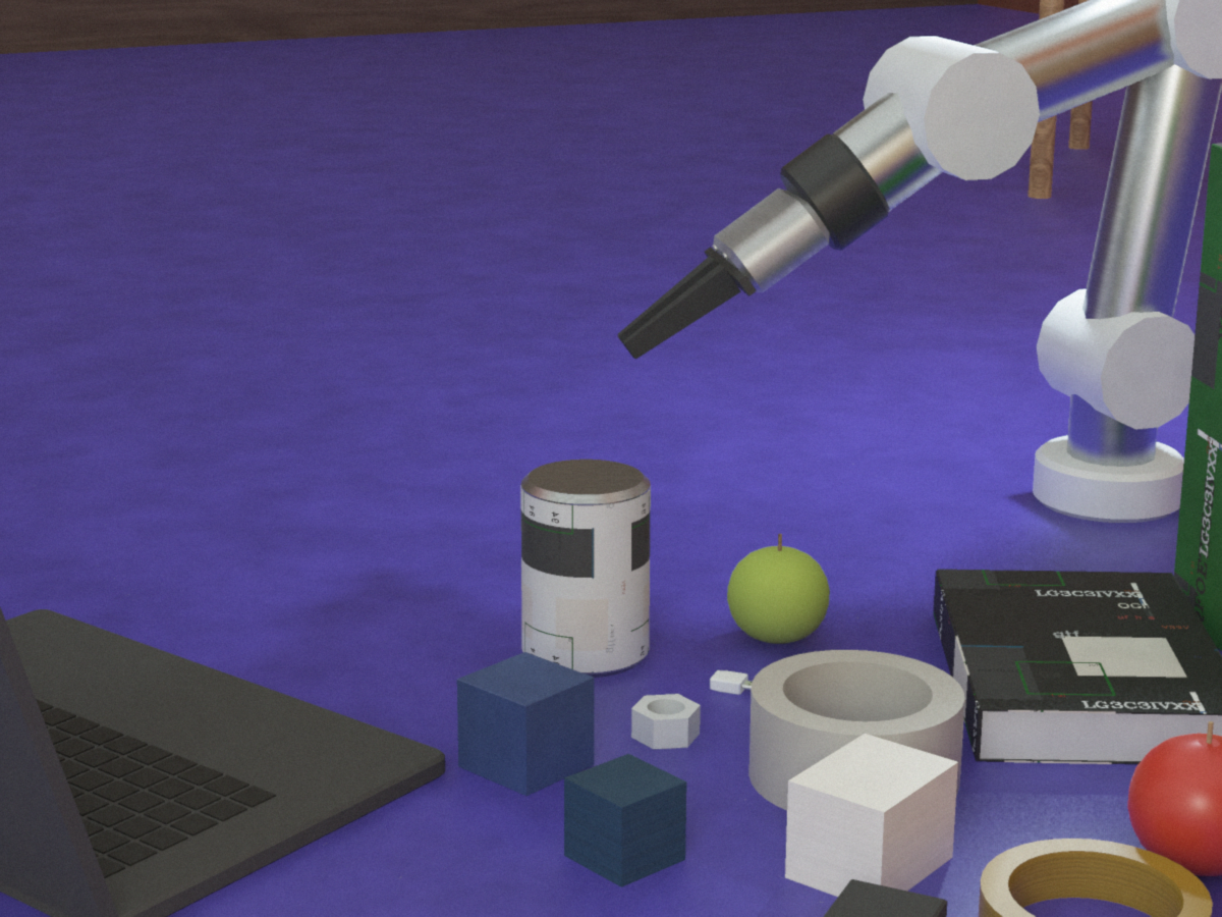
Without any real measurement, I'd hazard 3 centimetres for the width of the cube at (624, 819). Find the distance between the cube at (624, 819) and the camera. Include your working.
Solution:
Real span ~ 5.7 cm
Opposite edges: (564, 820), (685, 820)
Span in the image = 685 - 564 = 121 px
Focal length ~ 2190 px
Depth = focal length * real span / span in the image = 2190 * 5.7 / 121 = 103.2 cm
